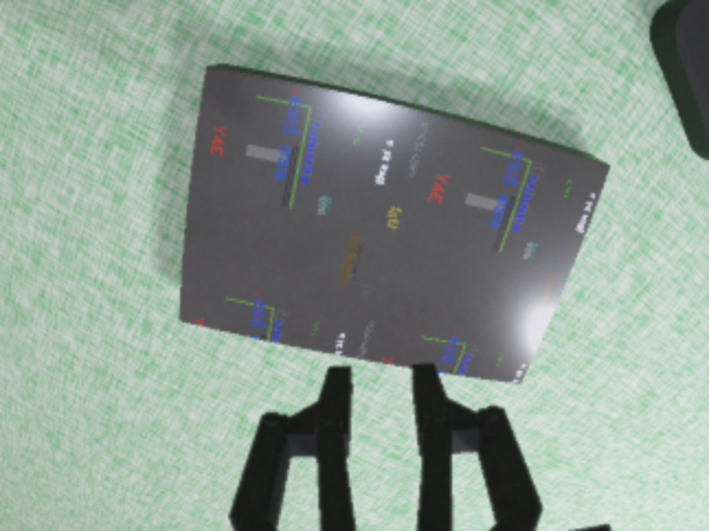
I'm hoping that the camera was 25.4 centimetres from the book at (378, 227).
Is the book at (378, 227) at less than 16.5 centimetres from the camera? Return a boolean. false
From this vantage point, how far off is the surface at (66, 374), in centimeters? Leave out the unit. 31.7
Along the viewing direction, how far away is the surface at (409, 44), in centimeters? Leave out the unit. 22.3
